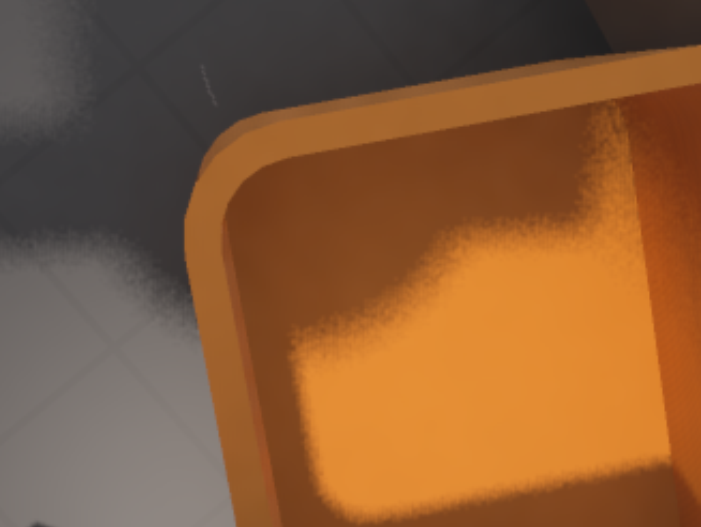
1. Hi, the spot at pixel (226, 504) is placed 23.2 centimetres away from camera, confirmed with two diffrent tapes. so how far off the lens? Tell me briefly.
23.2 centimetres, as you mentioned.
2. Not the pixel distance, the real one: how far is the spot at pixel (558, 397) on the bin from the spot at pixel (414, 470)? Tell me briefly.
I get 4.4 centimetres.
